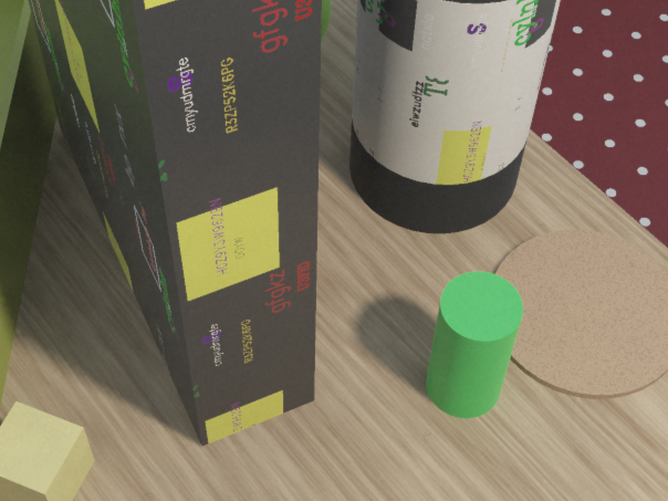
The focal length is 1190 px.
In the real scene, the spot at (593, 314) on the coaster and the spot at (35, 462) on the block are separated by 26 cm, point to point.
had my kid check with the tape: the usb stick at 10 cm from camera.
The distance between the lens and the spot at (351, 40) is 67 cm.
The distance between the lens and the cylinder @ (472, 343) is 49 cm.
